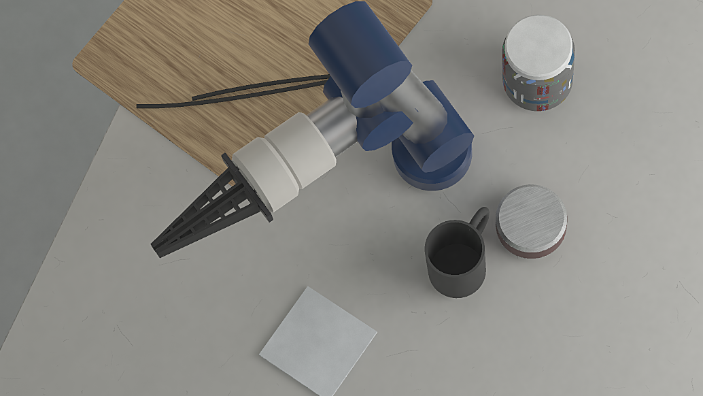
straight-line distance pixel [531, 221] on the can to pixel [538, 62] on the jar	0.2m
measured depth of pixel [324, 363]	2.2m
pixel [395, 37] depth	2.3m
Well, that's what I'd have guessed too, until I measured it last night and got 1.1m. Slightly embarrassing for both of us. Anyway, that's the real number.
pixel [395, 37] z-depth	1.1m
